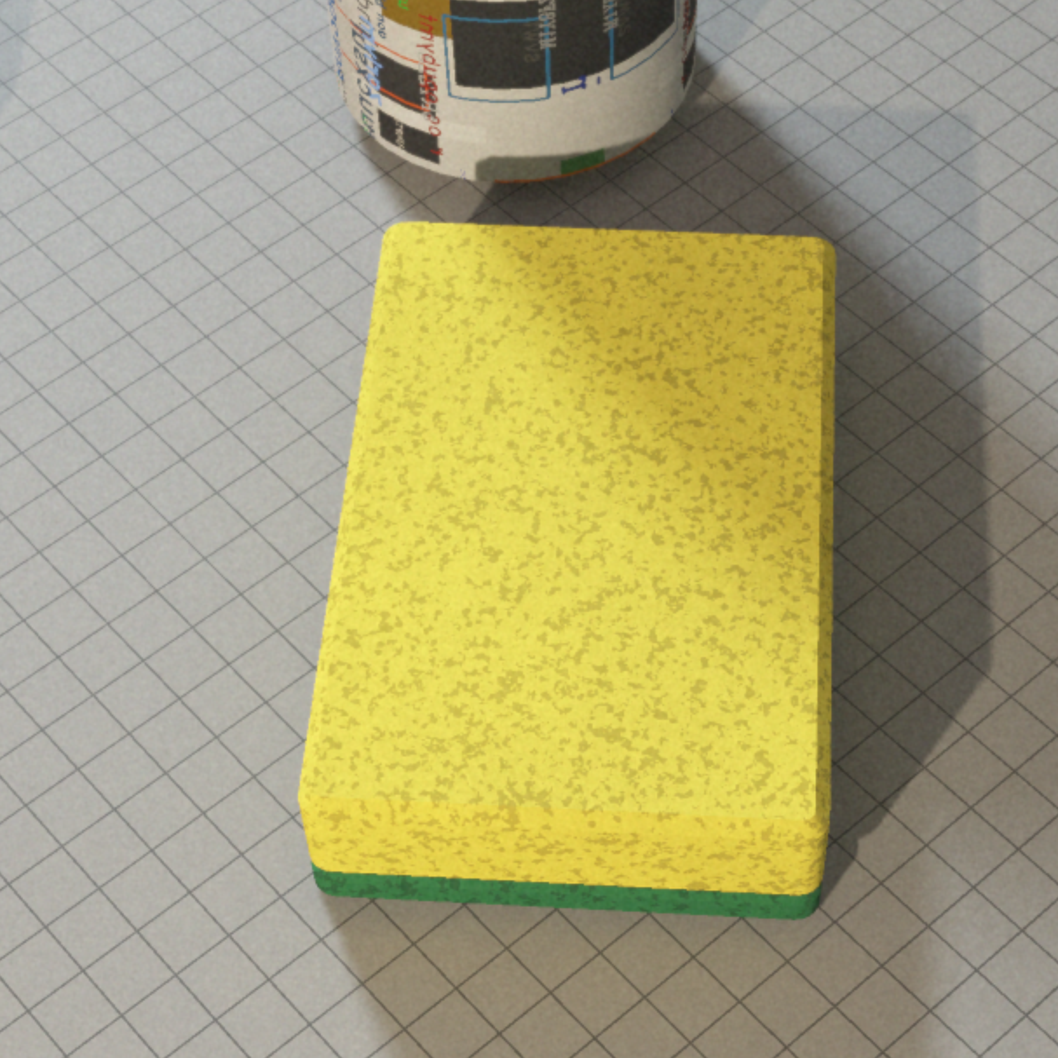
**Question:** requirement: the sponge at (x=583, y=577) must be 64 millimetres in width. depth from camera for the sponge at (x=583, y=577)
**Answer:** 356 millimetres

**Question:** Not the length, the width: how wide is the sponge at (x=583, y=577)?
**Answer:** 70 millimetres

